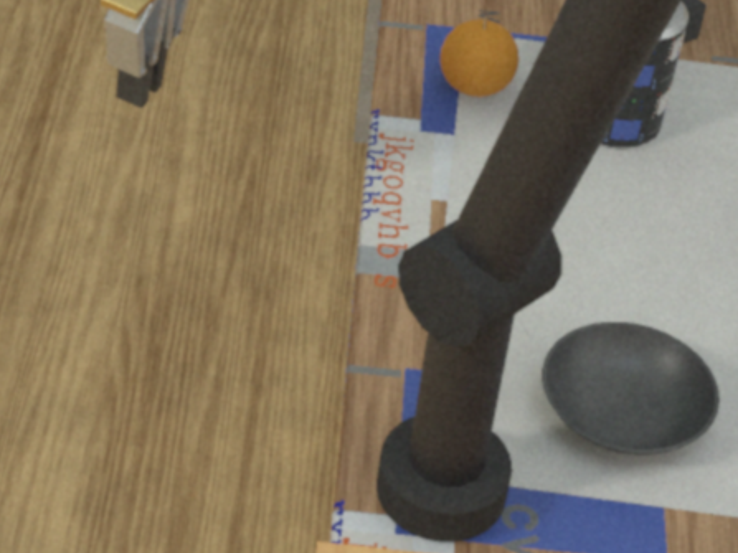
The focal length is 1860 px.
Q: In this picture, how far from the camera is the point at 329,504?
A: 83.3 in
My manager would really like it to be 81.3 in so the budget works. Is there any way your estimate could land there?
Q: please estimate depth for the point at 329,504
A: 83.3 in
